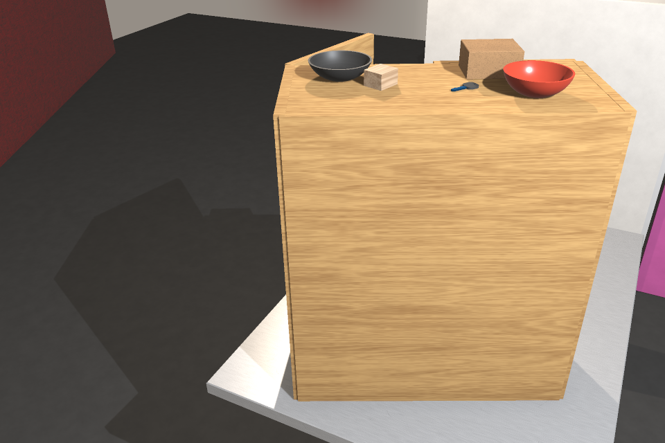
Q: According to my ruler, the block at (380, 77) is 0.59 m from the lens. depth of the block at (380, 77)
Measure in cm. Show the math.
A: Distance from the camera ≈ 59.0 cm (your figure)
There's nothing to calculate: the depth is 59.0 cm.
